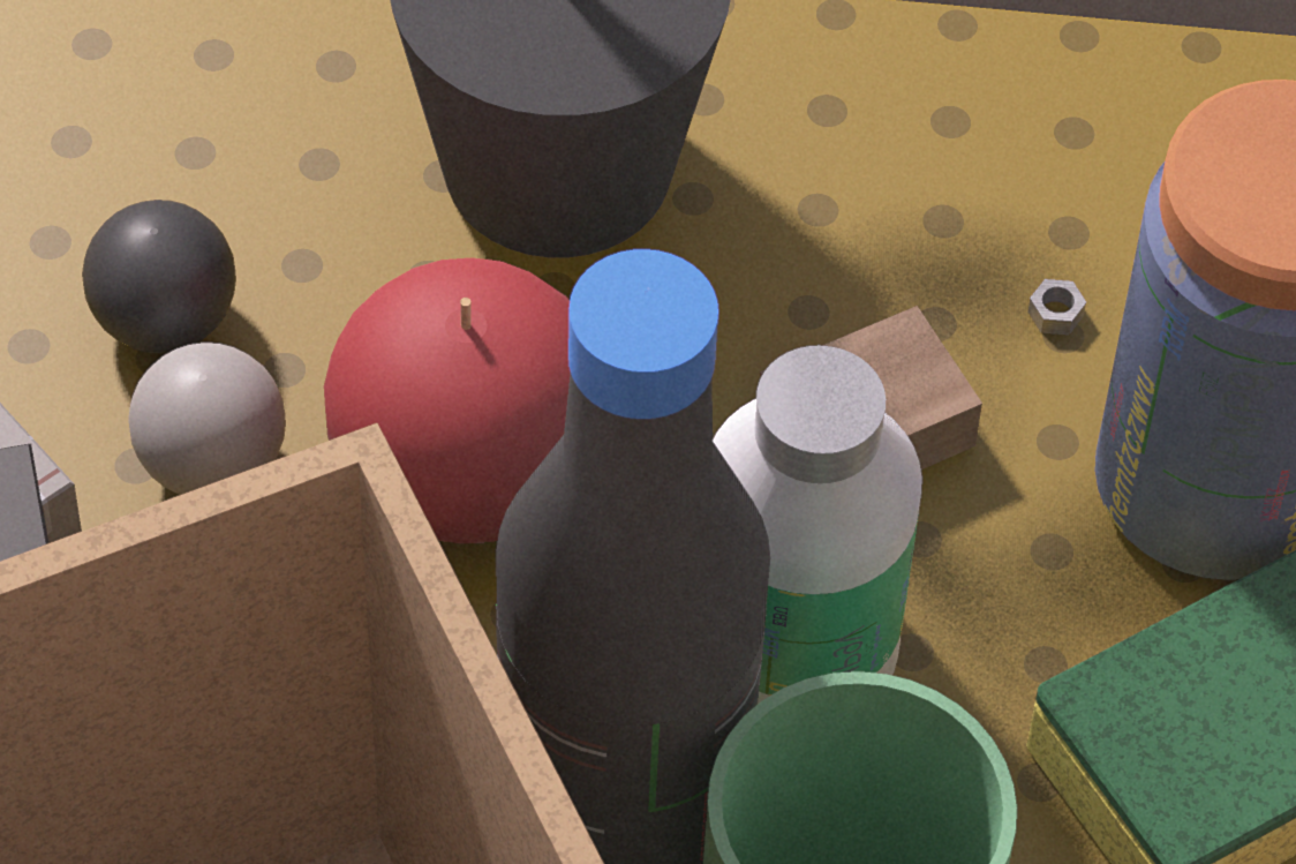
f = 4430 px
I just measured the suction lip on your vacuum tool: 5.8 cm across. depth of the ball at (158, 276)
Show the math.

Physical size ~ 3.9 cm
Edge pixels: (82, 276), (235, 276)
Apparent size = 235 - 82 = 153 px
Distance from the camera = focal length * physical size / apparent size = 4430 * 3.9 / 153 = 112.9 cm
